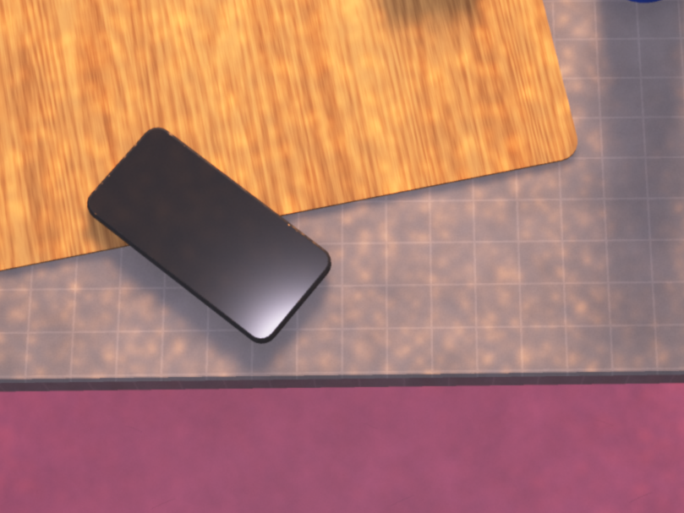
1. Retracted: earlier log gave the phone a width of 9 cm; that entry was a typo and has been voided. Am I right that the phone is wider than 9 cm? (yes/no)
no
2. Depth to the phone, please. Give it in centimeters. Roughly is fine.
119
